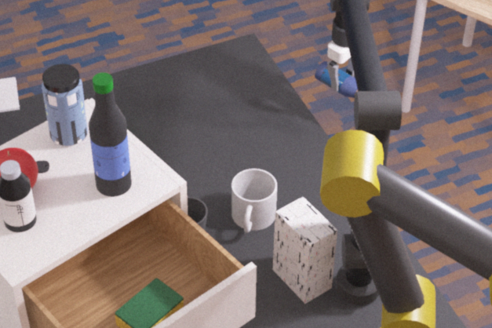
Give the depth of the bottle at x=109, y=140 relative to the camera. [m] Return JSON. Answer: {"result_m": 1.74}
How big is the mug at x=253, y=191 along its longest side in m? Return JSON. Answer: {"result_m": 0.12}
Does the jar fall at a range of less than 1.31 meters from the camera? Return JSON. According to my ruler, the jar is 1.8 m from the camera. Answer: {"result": false}
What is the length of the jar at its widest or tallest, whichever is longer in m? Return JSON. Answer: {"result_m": 0.14}
